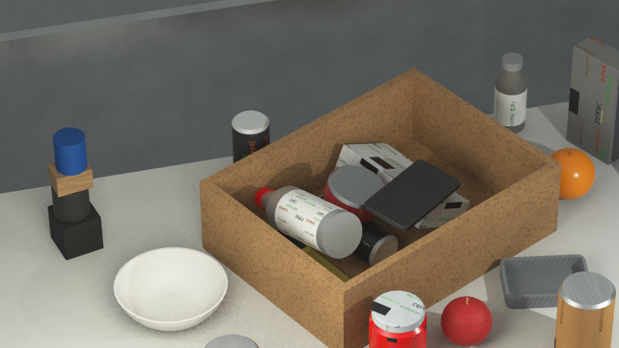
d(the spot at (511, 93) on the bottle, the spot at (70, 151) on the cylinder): 0.68 meters
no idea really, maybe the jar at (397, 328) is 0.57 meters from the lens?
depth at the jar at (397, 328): 2.93 meters
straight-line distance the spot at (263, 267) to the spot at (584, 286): 0.44 meters
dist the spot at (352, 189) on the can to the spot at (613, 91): 0.41 meters
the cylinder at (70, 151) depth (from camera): 3.09 meters
